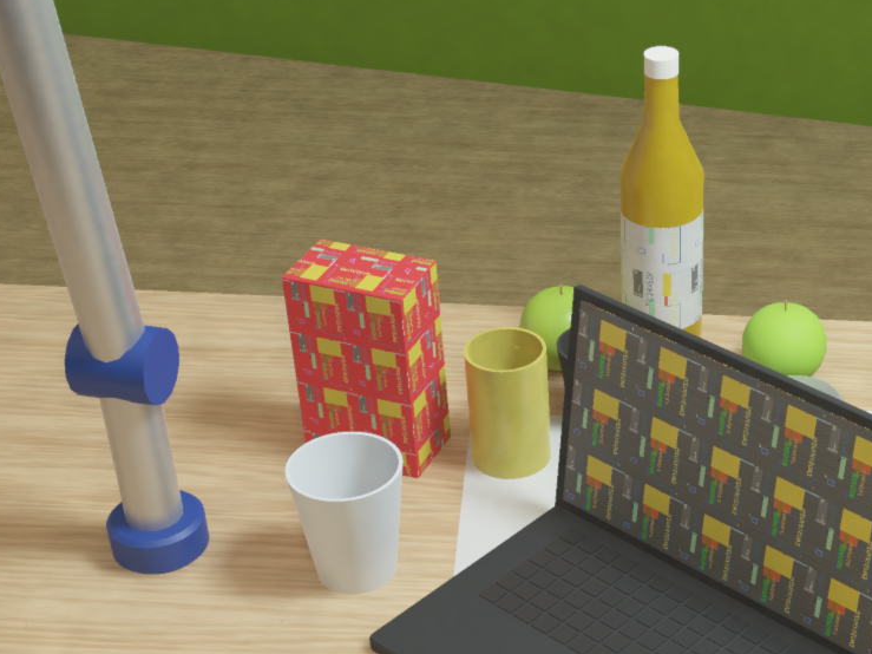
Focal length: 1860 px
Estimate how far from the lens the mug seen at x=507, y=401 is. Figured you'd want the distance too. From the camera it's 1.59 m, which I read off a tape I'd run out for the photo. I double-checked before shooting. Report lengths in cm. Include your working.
Distance ≈ 159.0 cm (from the question)
No estimate is needed, so the answer is 159.0 cm.
